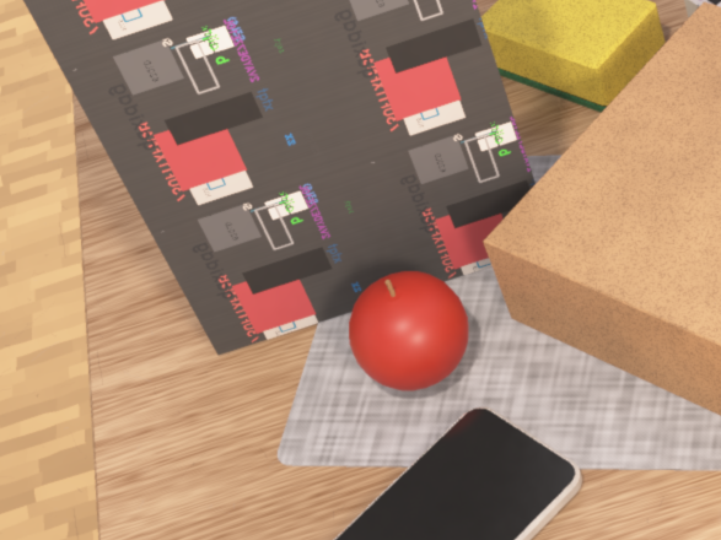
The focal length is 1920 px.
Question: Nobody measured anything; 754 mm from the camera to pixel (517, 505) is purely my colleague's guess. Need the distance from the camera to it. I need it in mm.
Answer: 911 mm from the camera.

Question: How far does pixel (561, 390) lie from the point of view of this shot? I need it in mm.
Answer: 960 mm, roughly.

